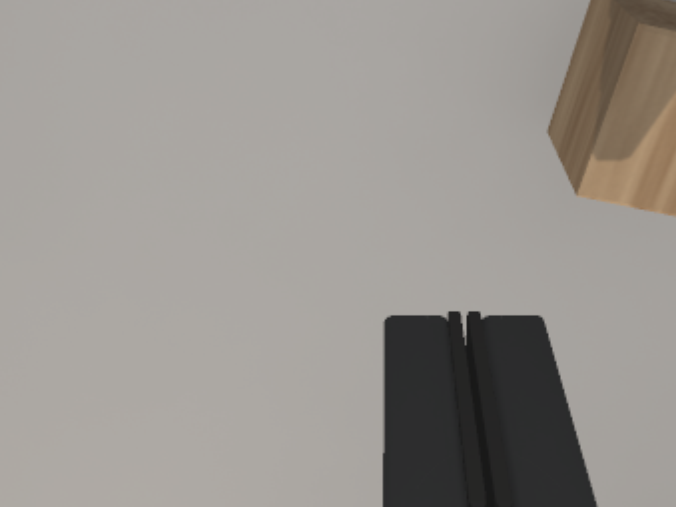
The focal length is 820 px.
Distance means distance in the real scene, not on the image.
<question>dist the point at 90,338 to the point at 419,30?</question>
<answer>Approximately 3.8 inches.</answer>
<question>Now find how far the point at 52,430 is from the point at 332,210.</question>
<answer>They're about 3.4 inches apart.</answer>
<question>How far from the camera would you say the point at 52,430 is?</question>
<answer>That's 7.7 inches.</answer>
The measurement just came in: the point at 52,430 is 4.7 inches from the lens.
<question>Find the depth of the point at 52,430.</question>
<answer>4.7 inches.</answer>
